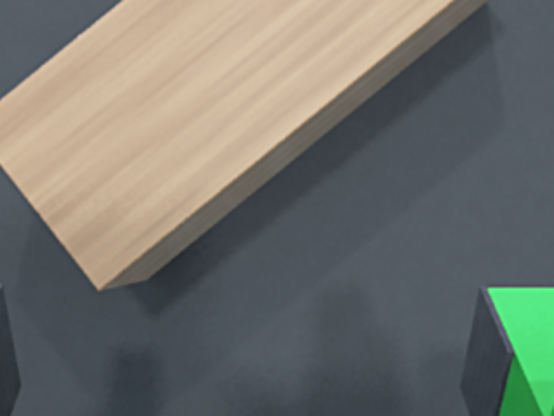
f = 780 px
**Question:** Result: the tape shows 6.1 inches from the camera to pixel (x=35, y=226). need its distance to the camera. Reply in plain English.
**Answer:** It's 6.1 inches away.

